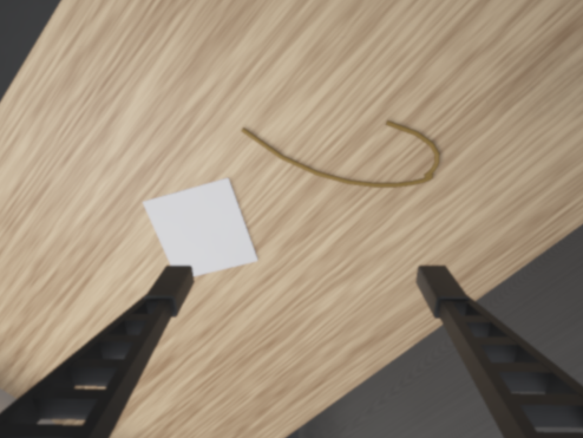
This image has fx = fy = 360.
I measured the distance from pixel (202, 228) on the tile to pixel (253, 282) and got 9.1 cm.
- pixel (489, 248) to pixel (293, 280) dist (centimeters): 22.8
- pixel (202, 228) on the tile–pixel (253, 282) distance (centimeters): 9.1
